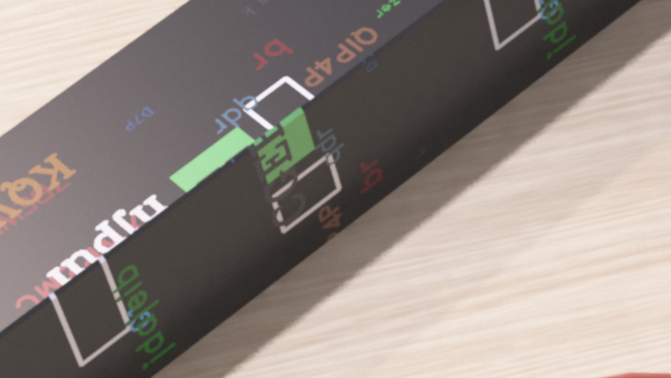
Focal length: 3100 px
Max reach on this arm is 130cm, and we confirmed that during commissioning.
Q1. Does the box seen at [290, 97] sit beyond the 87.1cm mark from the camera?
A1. No

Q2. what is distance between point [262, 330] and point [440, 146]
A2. Approximately 5.4cm

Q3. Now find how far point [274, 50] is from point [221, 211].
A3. Approximately 3.5cm

